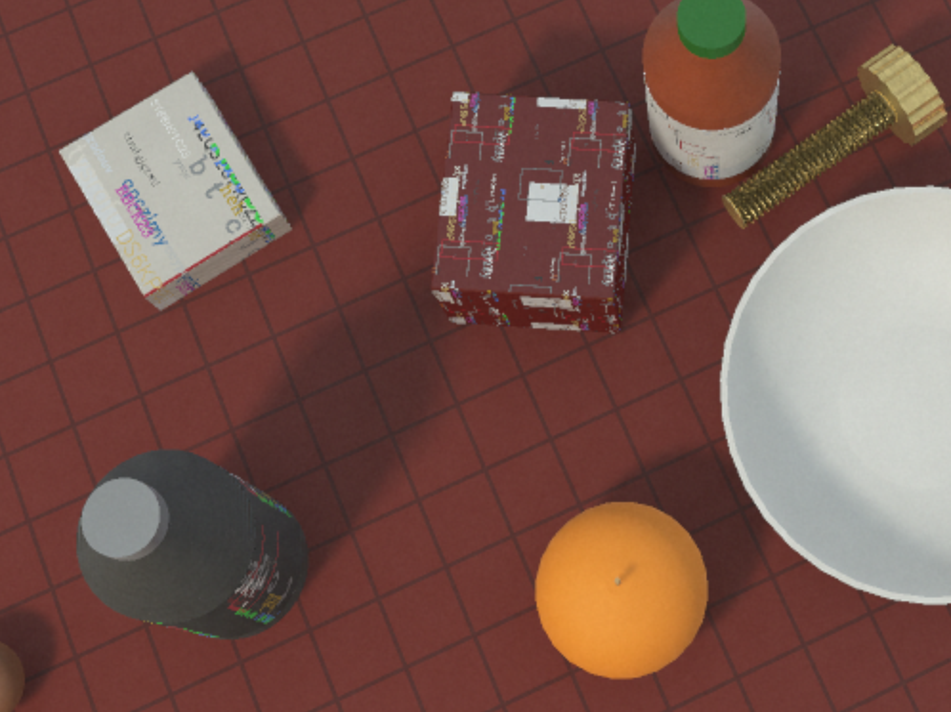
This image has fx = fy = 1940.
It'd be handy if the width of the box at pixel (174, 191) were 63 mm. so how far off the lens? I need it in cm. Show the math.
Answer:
True size ≈ 7.6 cm
Edge pixels: (107, 231), (243, 150)
Size in pixels = √((243 − 107)² + (231 − 150)²) = 158 px
Distance = focal length × true size / size in pixels = 1940 × 7.6 / 158 = 93.3 cm
